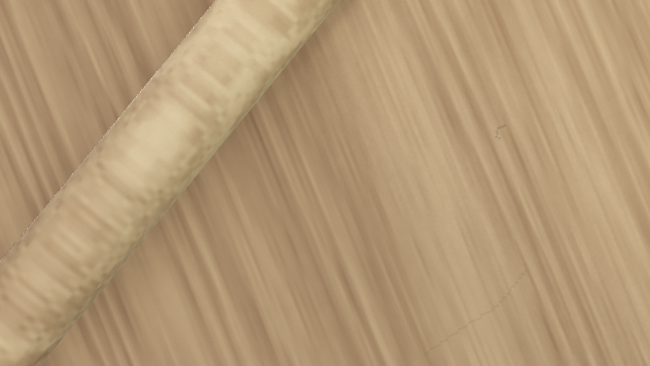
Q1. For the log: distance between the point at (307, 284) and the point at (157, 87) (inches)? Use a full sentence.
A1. A straight line from the point at (307, 284) to the point at (157, 87) would be 2.6 in long.

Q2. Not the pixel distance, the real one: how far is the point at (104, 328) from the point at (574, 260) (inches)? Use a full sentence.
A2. In the real scene, the point at (104, 328) and the point at (574, 260) are separated by 5 in, point to point.

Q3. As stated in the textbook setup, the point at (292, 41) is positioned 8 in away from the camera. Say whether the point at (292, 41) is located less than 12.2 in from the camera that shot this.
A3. yes

